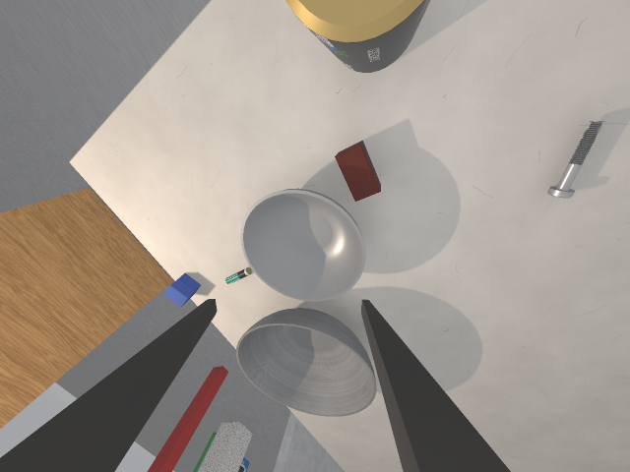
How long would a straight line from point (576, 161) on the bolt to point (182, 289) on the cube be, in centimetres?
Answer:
~44.6 cm
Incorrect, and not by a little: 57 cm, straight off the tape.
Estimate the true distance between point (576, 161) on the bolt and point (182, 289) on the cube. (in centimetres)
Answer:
57 cm
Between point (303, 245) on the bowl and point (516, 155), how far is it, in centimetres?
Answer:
~27.4 cm
